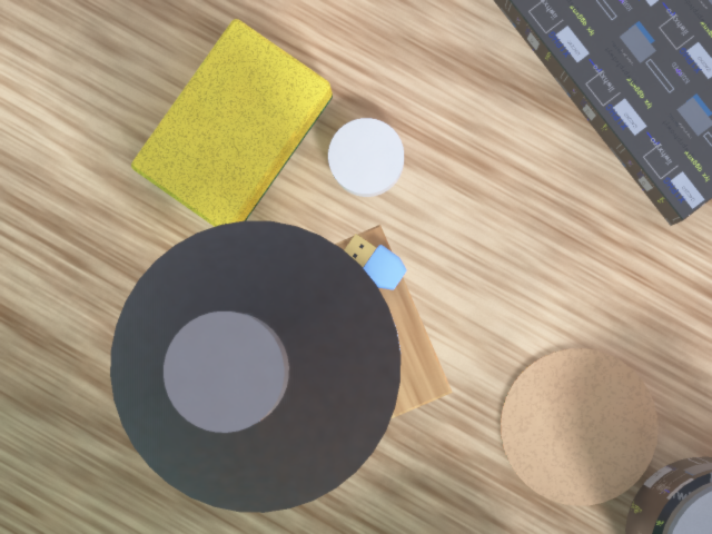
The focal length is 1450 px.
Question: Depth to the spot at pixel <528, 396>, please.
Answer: Approx. 83.5cm

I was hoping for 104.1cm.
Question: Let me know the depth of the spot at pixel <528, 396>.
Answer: Approx. 83.5cm

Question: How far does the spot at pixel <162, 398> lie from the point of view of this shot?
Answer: Approx. 39.8cm

